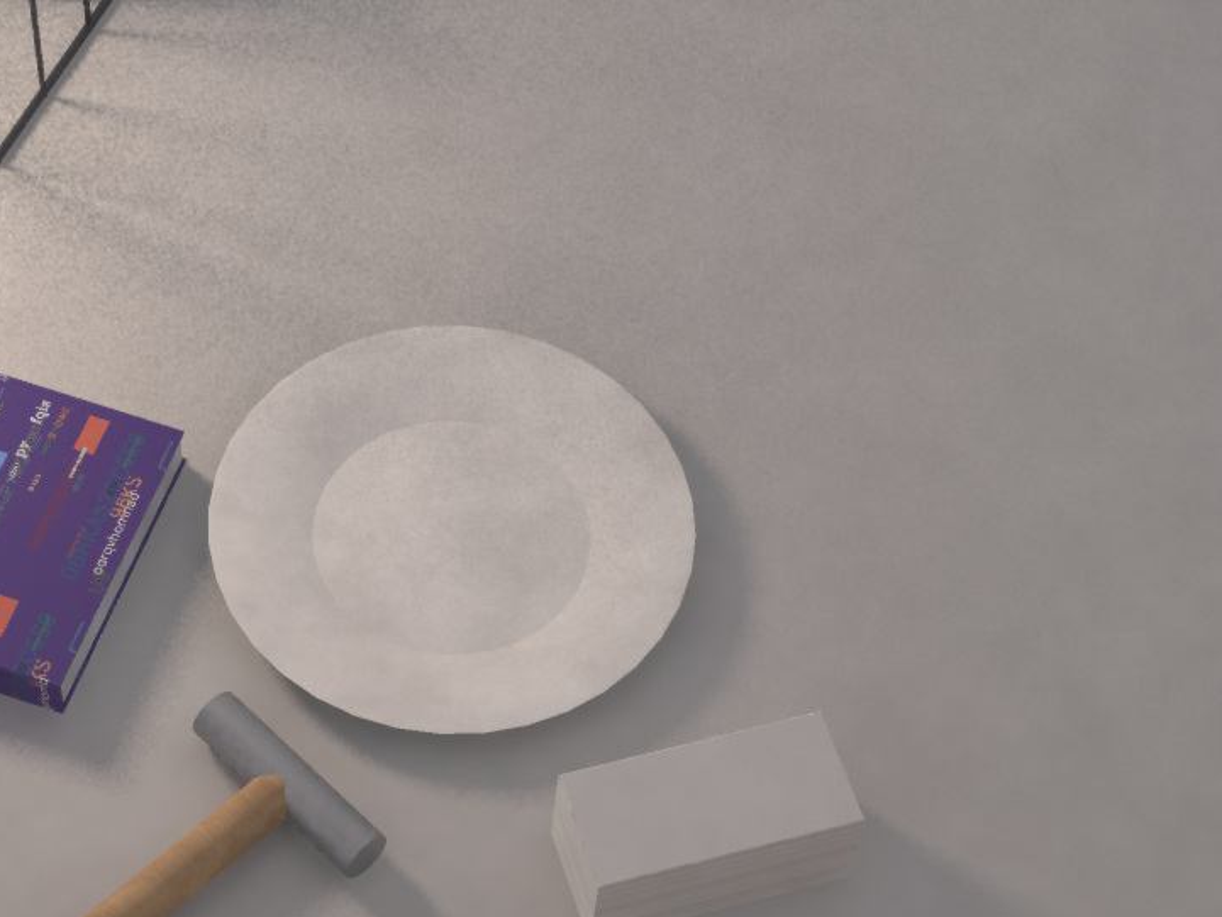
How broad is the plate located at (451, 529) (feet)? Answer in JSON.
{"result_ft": 0.8}
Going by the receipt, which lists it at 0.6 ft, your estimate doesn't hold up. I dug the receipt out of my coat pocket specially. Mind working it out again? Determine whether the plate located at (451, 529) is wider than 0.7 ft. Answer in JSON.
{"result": false}
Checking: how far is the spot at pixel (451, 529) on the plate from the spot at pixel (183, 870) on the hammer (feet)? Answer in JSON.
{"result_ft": 0.6}
